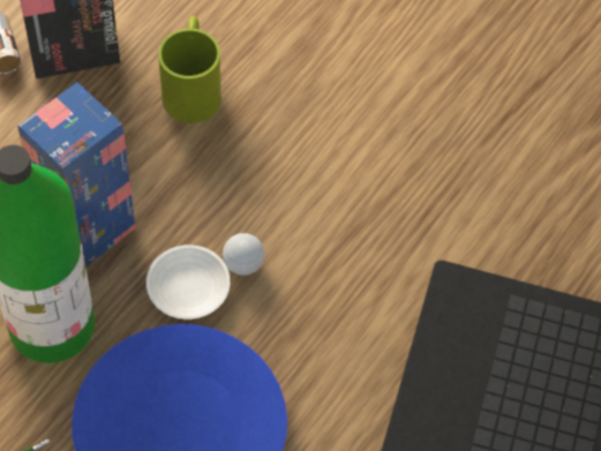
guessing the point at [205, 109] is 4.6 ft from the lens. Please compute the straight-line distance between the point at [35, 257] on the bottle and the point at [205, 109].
1.2 ft
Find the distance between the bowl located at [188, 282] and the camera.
Looks like 5.3 ft.
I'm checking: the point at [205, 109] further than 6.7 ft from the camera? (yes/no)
No.
